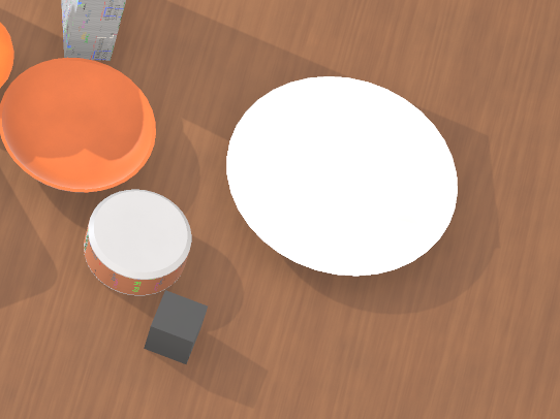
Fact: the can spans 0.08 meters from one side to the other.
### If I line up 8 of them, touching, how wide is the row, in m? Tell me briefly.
Going by the figure you gave, it's 0.64 meters.

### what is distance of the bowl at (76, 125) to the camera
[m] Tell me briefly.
The depth is 3.63 meters.

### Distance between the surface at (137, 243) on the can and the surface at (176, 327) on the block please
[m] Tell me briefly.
Straight line: 0.08 meters.

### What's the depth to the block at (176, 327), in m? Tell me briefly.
3.51 meters from the camera.

